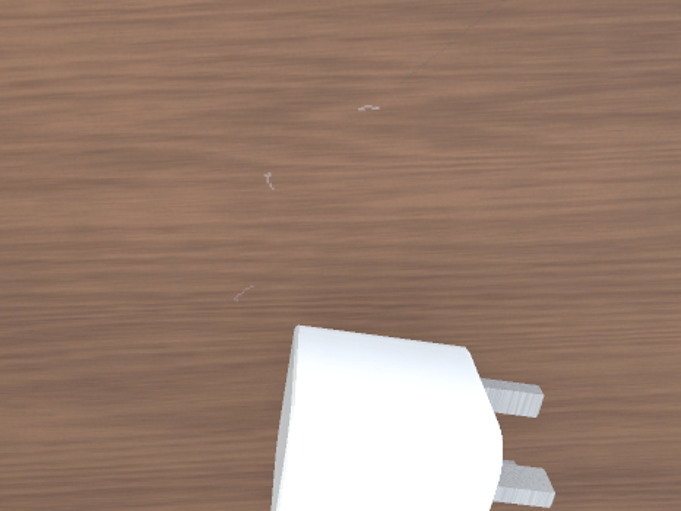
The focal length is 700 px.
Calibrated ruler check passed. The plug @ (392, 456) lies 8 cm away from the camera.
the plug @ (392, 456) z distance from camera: 8 cm
